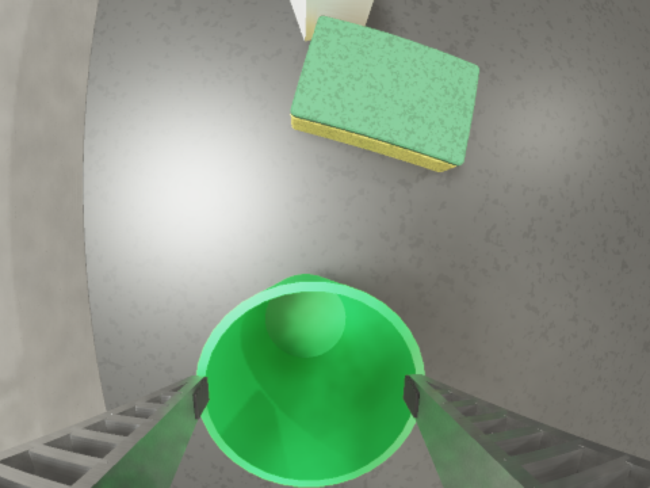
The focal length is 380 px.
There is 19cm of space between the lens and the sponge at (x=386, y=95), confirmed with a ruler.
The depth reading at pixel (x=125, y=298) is 22cm.
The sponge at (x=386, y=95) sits 19cm from the camera.
